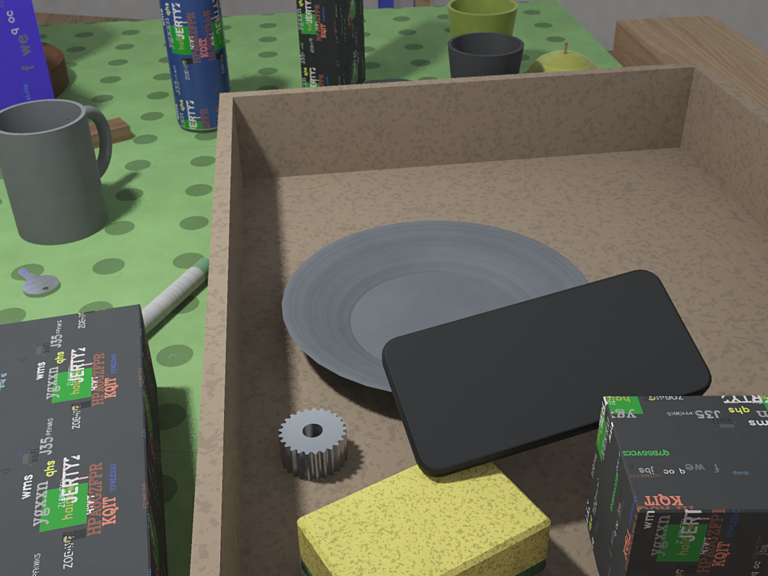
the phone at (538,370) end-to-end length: 14.7 centimetres
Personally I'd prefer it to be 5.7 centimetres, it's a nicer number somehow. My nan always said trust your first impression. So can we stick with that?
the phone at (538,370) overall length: 14.7 centimetres
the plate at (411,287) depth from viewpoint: 58.5 centimetres
